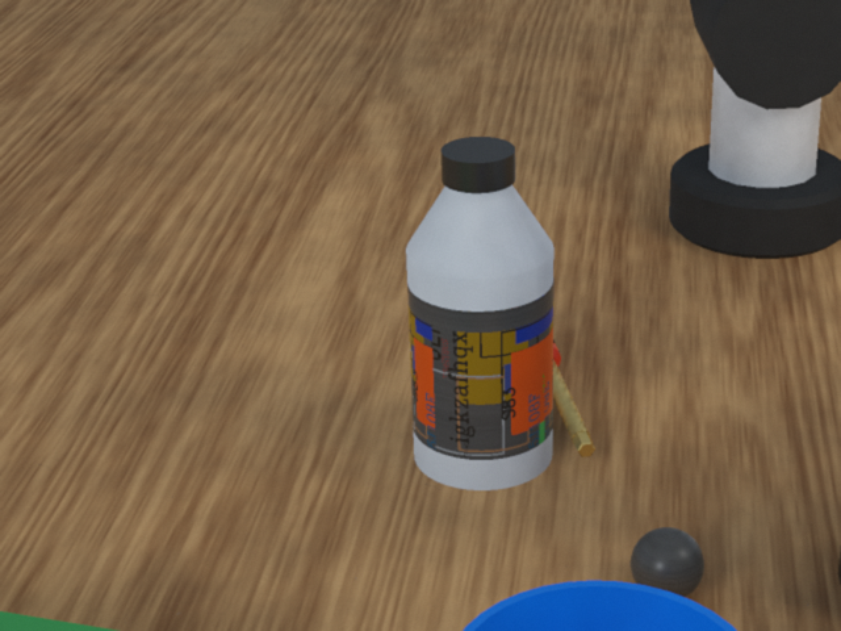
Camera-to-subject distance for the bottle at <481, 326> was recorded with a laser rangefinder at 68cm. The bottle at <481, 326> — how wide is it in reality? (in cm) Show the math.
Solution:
Distance = 68.0 cm (your figure)
Endpoints: (409, 313), (552, 313)
Span in pixels = 552 − 409 = 143 px
Focal length ≈ 1630 px
True span = distance × span in pixels / focal length = 68.0 × 143 / 1630 = 6.0 cm
